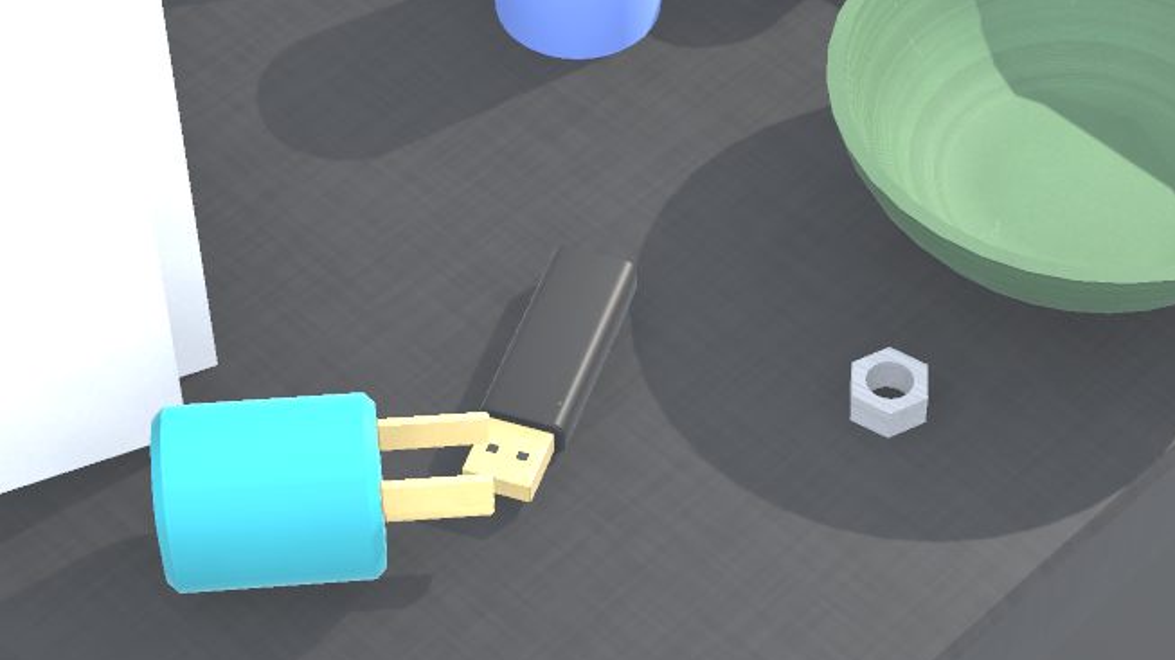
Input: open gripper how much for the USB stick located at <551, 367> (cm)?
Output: The width of the USB stick located at <551, 367> is 1.6 centimetres.
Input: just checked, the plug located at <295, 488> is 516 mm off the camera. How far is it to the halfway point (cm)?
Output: That would be 25.8 centimetres.
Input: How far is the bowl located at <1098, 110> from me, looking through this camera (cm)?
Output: The distance from the camera to the bowl located at <1098, 110> is 60.5 centimetres.
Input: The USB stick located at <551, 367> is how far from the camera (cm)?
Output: In camera coordinates, the USB stick located at <551, 367> has a depth of 55.9 centimetres.
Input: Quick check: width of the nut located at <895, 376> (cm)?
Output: In reality, the nut located at <895, 376> is 1.3 centimetres wide.
